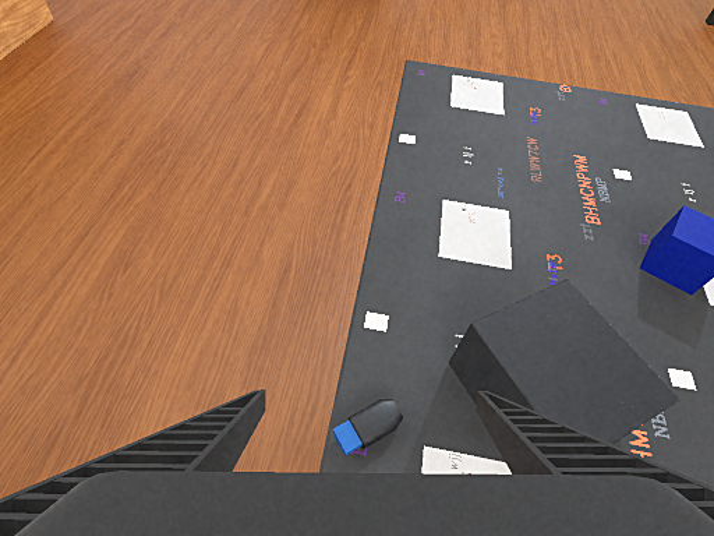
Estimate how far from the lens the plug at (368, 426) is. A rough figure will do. 9 inches
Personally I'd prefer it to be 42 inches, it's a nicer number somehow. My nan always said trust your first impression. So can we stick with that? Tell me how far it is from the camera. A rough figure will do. 9 inches
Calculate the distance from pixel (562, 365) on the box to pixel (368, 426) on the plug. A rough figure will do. 4 inches
